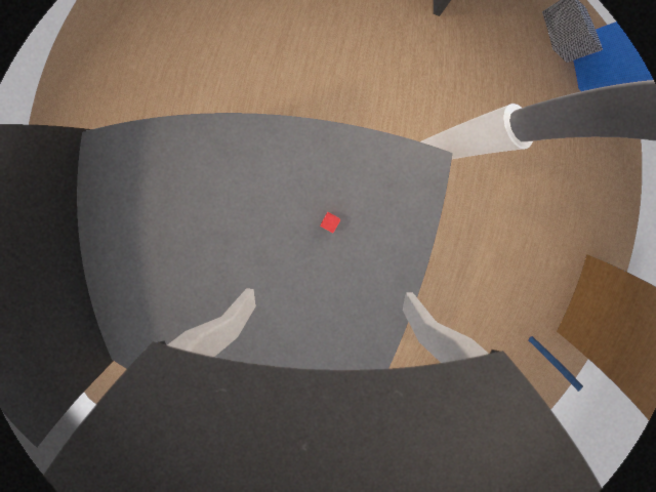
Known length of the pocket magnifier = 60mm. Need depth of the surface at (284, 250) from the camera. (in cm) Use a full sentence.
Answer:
The camera sees the surface at (284, 250) at a depth of 36.5 cm.
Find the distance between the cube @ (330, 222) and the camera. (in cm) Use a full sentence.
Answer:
Relative to the camera, the cube @ (330, 222) sits at a depth of 33 cm.
